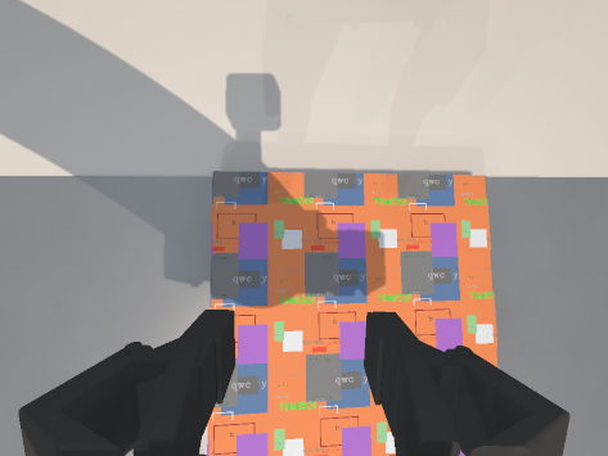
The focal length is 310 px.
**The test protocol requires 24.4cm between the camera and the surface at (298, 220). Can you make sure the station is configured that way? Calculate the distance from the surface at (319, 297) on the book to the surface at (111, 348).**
about 12.1cm

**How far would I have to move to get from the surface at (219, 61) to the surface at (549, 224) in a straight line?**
about 24.4cm

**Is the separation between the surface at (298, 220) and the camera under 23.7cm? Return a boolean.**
true

